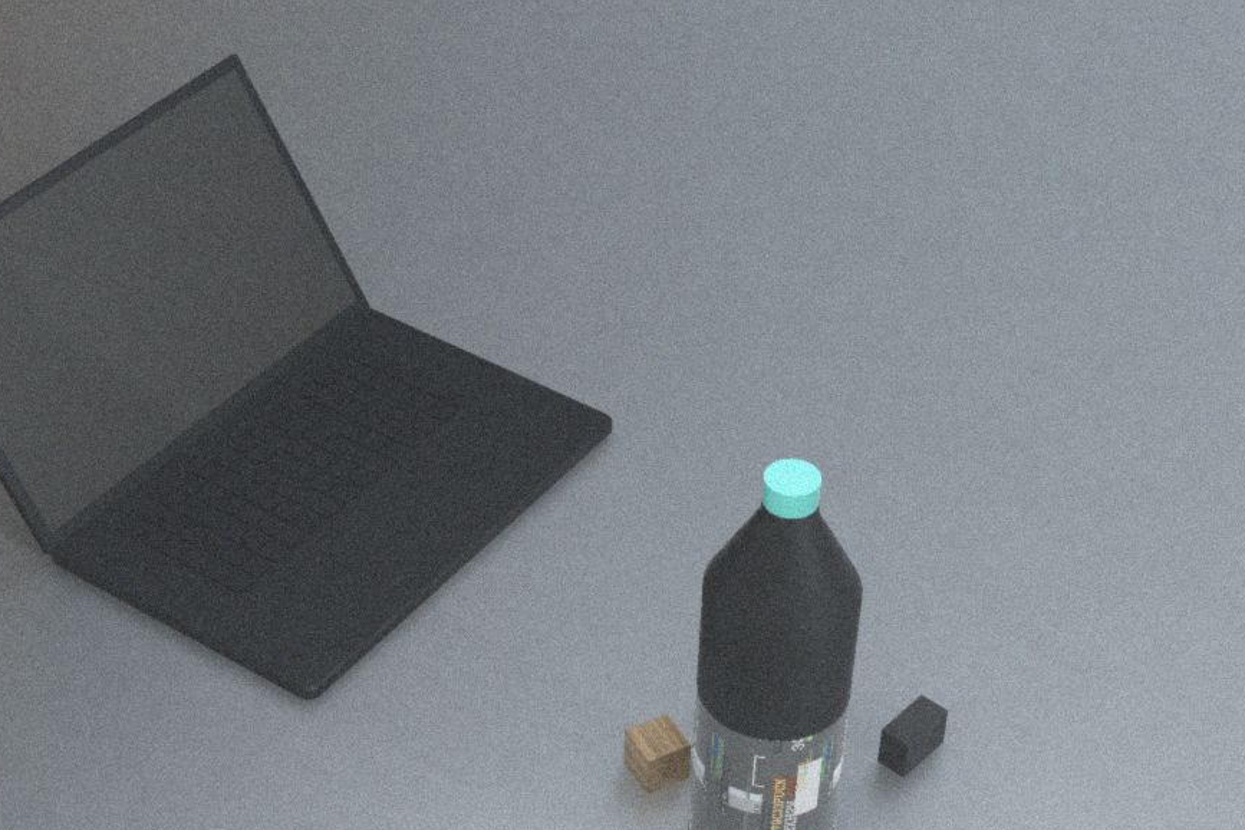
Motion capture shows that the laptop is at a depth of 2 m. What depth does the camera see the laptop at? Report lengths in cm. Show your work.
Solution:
Distance from the camera = 200.0 cm (as stated)
Answer: 200.0 cm
